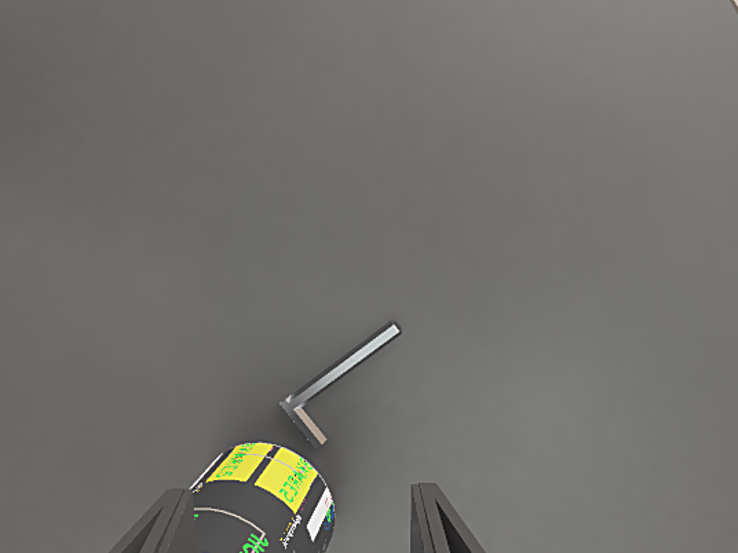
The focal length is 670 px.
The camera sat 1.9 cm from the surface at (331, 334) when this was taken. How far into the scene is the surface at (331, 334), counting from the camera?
Roughly 32.5 cm. The 1.9 cm figure must have the wrong number or unit.
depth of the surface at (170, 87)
around 31.6 cm
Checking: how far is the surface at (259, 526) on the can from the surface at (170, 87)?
around 20.5 cm
